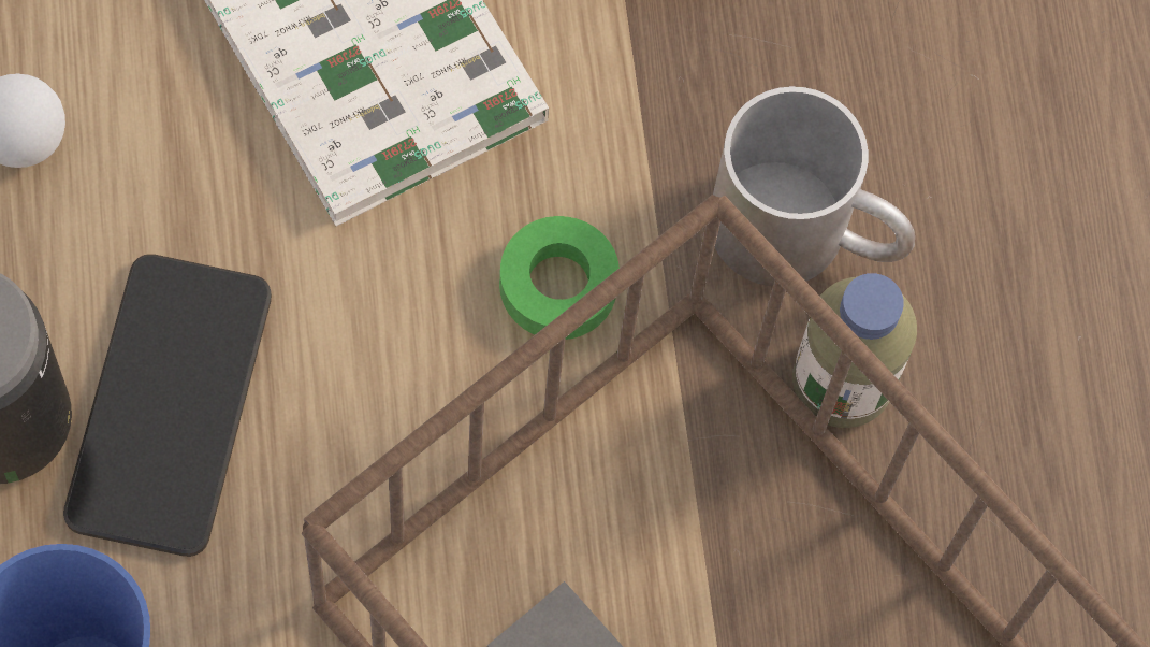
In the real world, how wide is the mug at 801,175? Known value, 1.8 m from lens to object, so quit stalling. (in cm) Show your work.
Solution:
Distance = 180.0 cm (your figure)
Edge pixels: (749, 218), (867, 157)
Span in pixels = √((867 - 749)² + (218 - 157)²) = 133 px
Focal length ≈ 2920 px
True span = distance × span in pixels / focal length = 180.0 × 133 / 2920 = 8.2 cm
